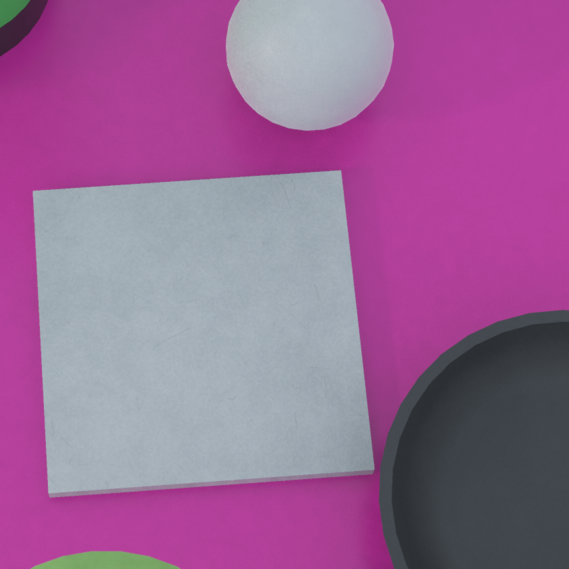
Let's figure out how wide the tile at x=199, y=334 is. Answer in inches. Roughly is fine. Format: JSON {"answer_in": 3}
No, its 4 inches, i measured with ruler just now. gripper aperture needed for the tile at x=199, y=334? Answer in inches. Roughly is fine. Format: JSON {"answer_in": 4}
